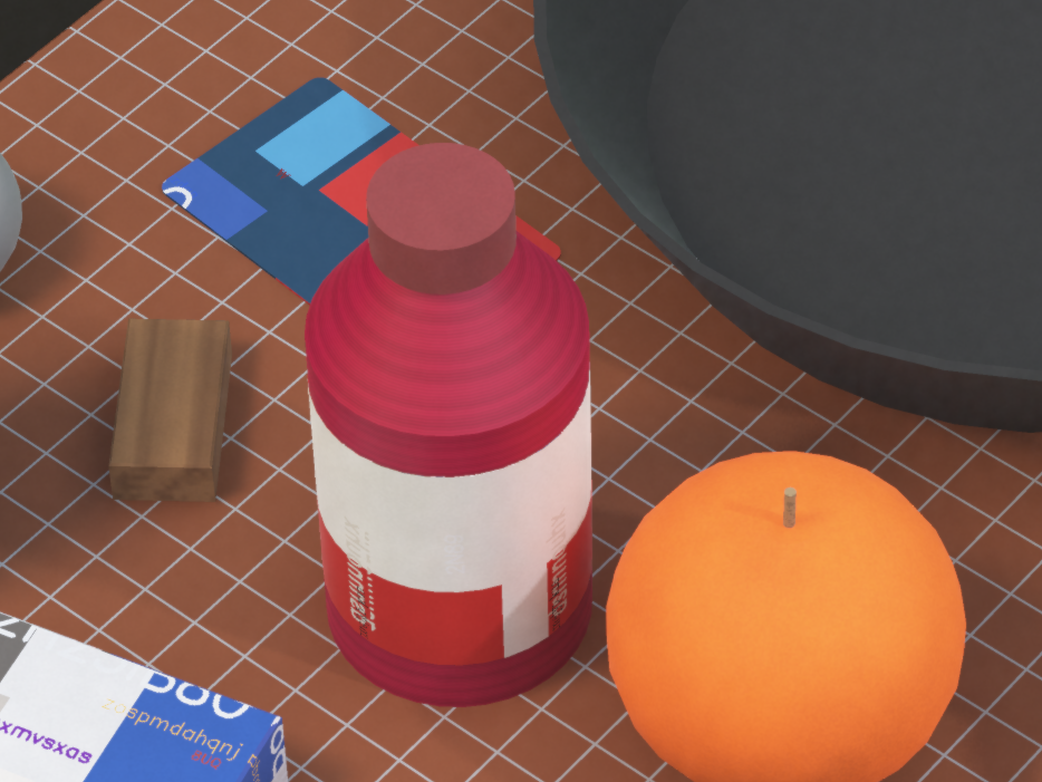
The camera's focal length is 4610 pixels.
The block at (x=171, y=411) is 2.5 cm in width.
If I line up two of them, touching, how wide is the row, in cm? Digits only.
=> 5
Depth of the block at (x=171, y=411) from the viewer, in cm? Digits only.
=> 106.2
